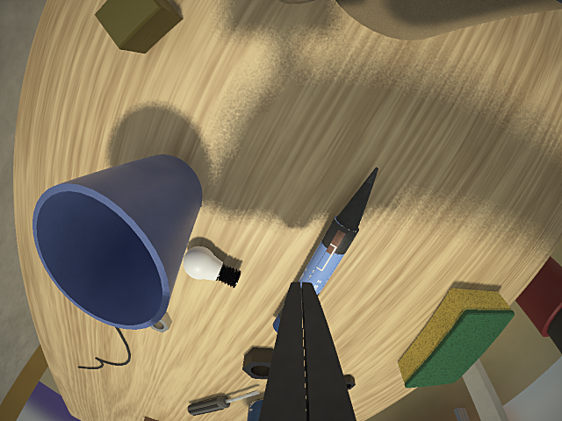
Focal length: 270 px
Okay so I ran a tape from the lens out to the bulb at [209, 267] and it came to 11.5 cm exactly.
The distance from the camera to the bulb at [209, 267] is 11.5 cm.
